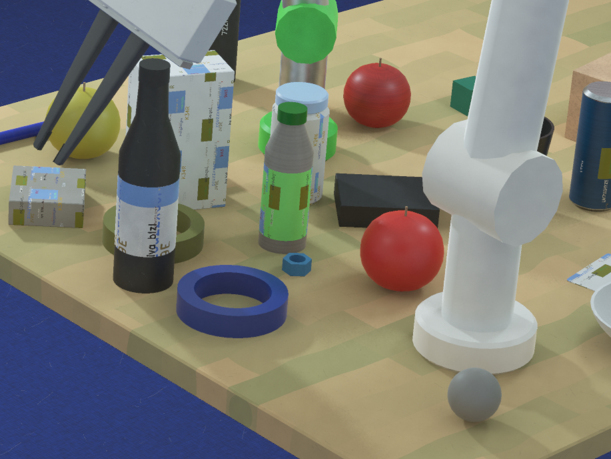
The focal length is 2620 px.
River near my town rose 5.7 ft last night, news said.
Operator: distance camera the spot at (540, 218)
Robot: 8 ft
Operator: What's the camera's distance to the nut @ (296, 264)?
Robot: 8.6 ft
